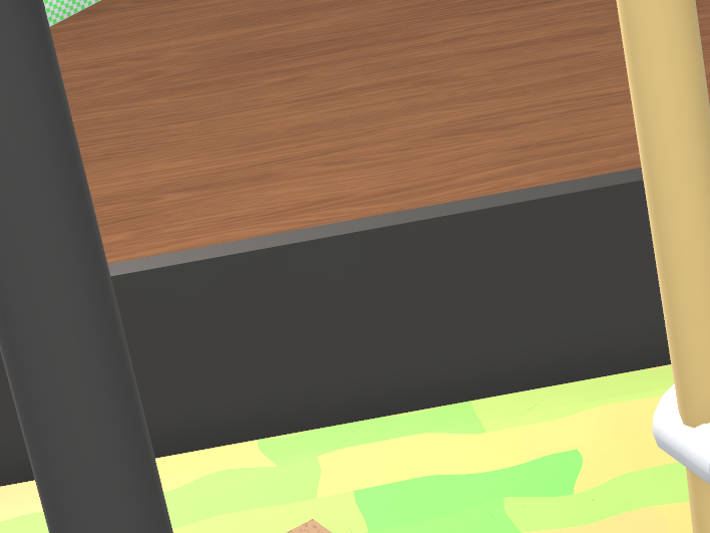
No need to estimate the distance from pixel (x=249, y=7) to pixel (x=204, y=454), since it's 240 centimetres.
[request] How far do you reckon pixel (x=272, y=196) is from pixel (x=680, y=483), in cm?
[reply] about 188.5 centimetres
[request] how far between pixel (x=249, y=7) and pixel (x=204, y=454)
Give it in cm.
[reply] 240 centimetres
